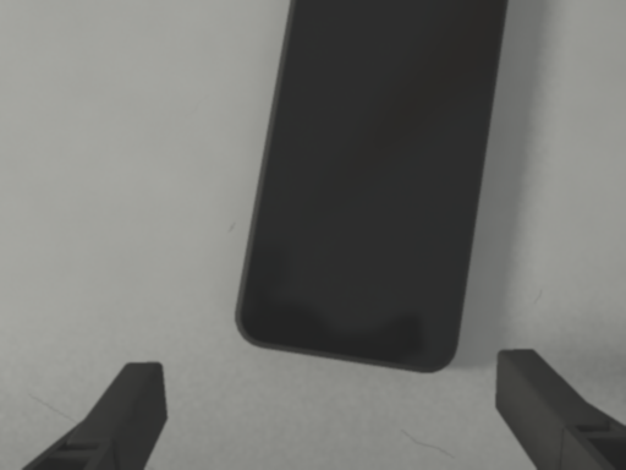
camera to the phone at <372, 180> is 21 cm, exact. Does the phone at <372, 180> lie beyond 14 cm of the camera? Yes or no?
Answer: yes
